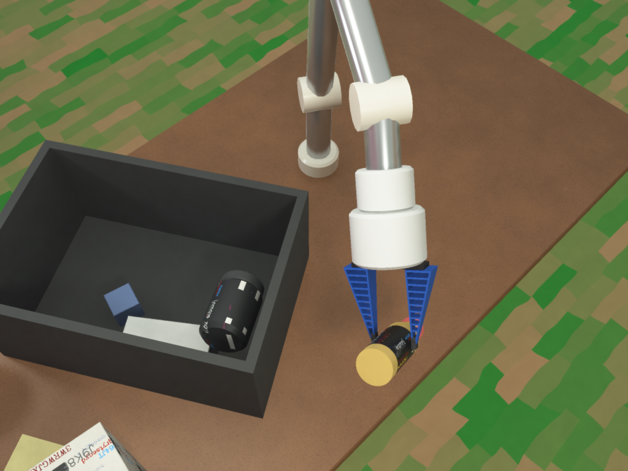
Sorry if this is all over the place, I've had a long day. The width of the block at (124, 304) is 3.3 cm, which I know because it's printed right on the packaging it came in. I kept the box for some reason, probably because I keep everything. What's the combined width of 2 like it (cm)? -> Going by the figure you gave, it's 6.6 cm.
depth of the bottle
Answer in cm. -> That's 58.5 cm.
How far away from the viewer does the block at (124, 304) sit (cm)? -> That's 77.6 cm.
